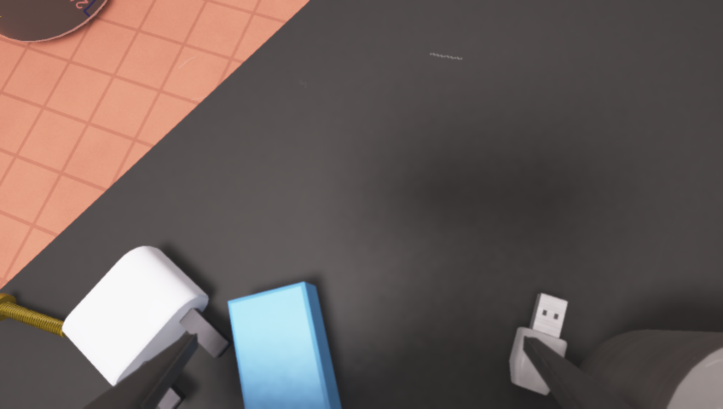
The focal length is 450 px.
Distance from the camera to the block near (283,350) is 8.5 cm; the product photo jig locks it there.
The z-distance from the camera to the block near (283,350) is 8.5 cm.
